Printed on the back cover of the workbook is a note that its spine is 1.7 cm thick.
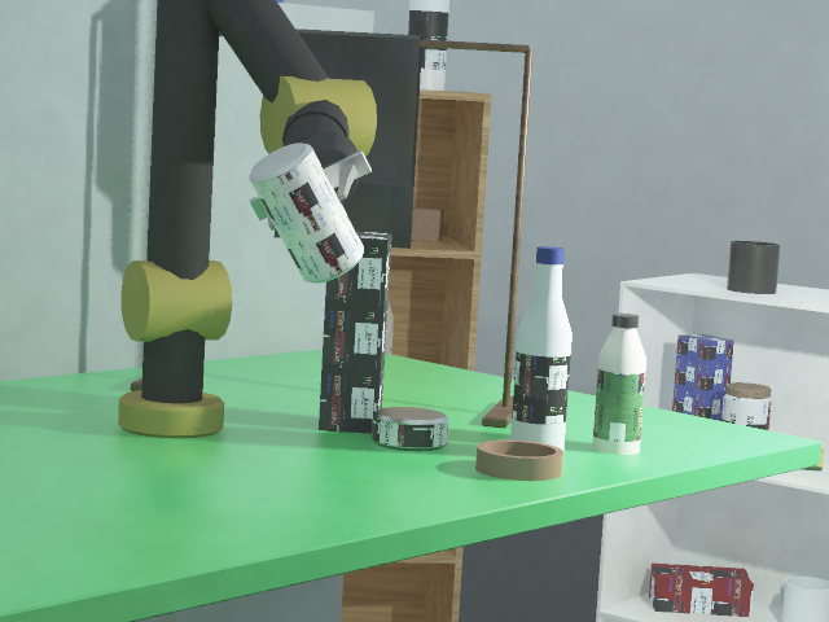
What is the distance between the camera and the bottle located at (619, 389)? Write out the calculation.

Real span ≈ 5.2 cm
Edges: (598, 382), (644, 385)
Span in pixels = √((644 - 598)² + (385 - 382)²) = 46 px
Focal length ≈ 1820 px
Distance from the camera = focal length · real span / span in pixels = 1820 · 5.2 / 46 = 205.7 cm
